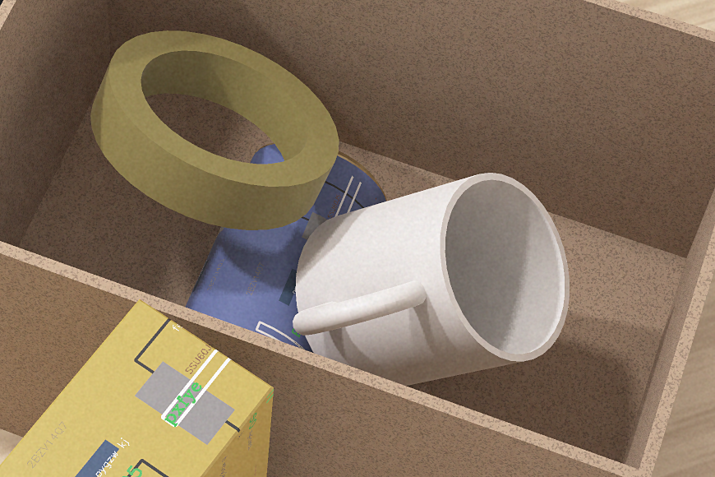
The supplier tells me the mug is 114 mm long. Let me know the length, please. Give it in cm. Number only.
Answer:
11.4
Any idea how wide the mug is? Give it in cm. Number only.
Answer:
7.6
